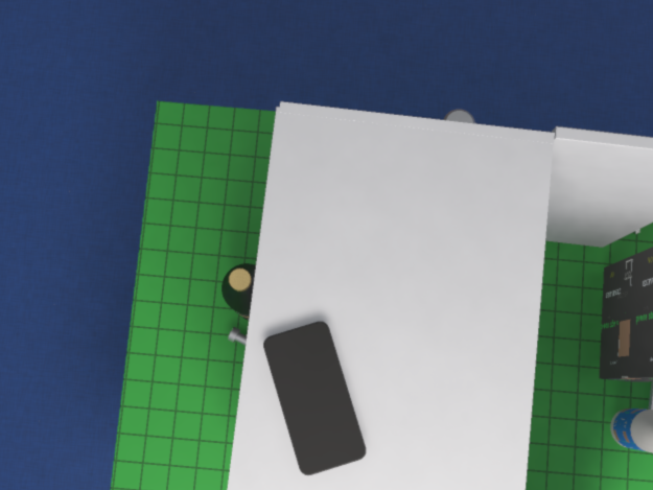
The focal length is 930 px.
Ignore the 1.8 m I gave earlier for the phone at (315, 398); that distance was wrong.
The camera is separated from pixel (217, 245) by 1.62 m.
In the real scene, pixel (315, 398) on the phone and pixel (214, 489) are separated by 0.67 m, point to point.
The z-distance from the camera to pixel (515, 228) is 1 m.
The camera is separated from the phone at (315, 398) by 0.96 m.
